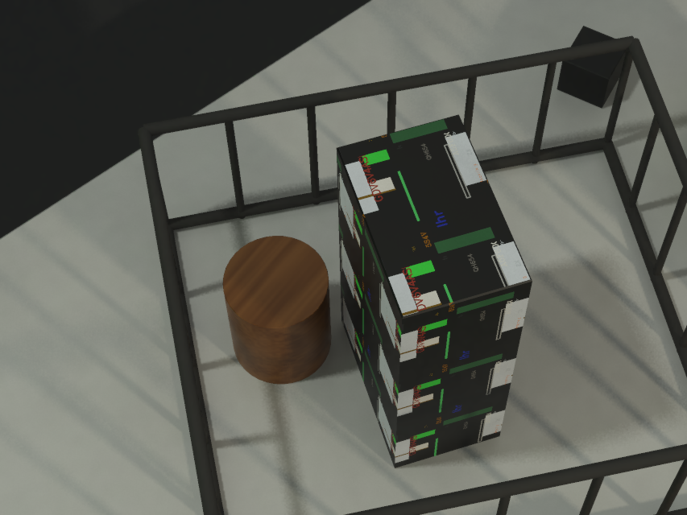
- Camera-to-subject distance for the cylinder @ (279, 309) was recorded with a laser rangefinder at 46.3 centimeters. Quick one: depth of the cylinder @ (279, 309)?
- 46.3 centimeters
